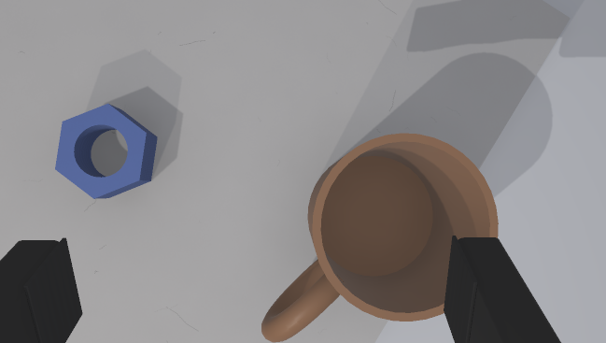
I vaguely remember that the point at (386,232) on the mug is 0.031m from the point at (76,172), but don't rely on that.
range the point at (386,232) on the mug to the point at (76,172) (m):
0.15
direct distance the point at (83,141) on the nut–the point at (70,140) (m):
0.009
